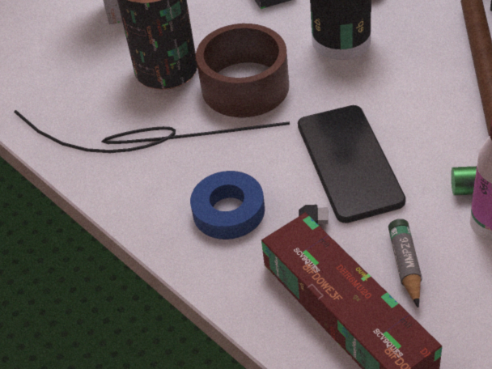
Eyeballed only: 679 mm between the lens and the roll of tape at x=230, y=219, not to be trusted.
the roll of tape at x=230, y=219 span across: 67 mm
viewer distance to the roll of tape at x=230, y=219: 859 mm
